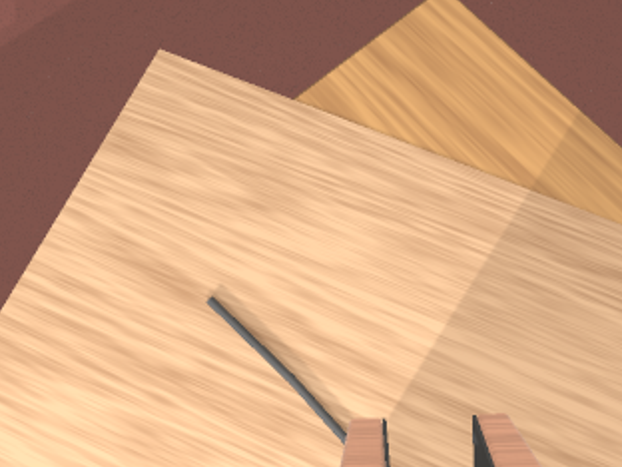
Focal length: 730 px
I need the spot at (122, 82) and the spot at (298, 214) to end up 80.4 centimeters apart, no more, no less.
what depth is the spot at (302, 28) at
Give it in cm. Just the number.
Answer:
120.7
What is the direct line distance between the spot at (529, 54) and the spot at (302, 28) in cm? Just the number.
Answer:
38.3
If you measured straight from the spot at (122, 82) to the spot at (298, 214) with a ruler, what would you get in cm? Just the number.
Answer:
89.6
